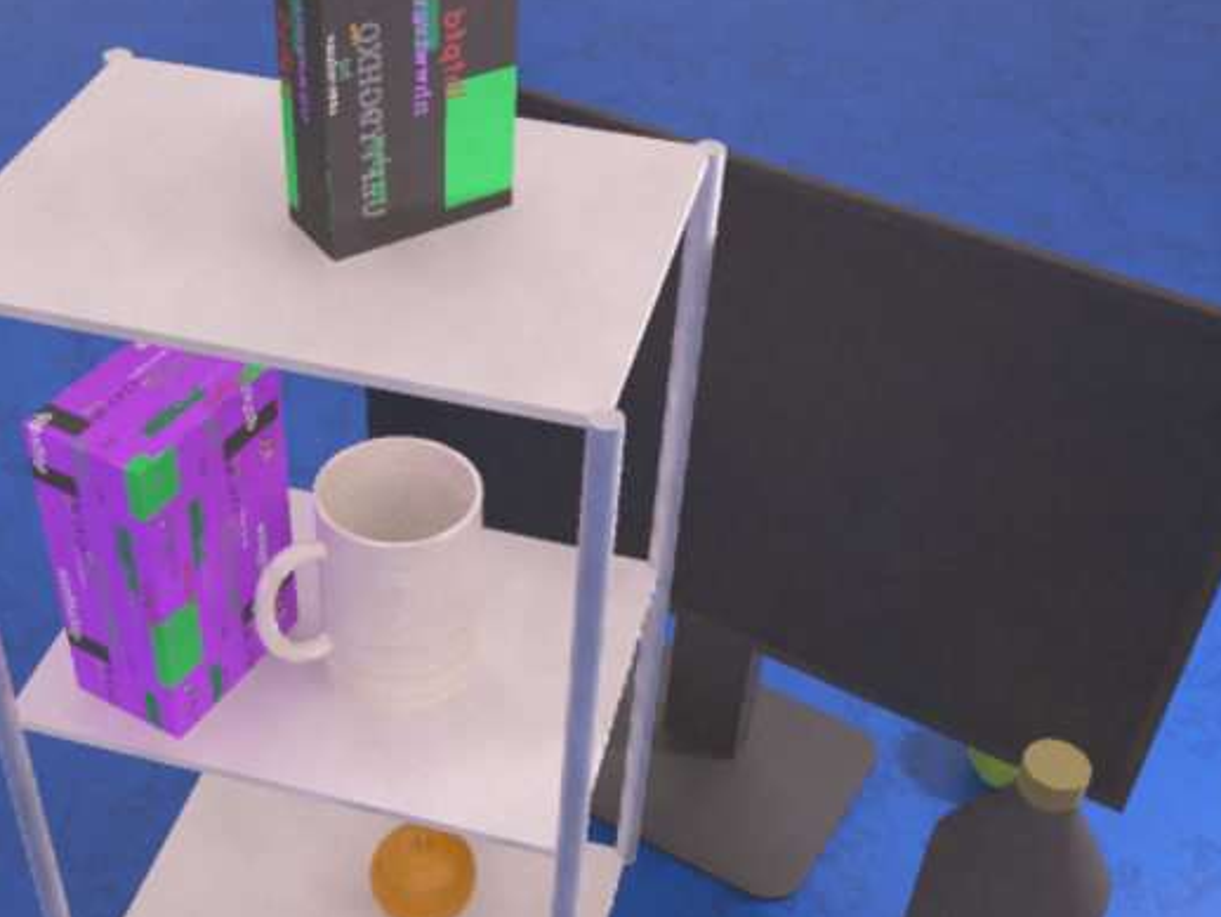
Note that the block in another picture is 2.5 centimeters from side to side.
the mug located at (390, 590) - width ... 10.3 centimeters.
